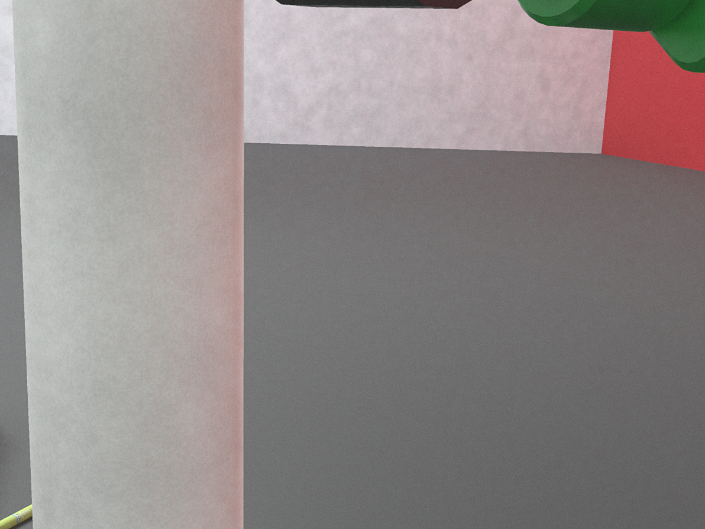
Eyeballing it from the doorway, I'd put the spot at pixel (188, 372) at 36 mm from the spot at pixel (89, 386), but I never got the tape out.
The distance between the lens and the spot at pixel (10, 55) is 3867 mm.
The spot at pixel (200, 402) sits 236 mm from the camera.
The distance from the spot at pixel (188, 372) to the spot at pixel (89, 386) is 20 mm.
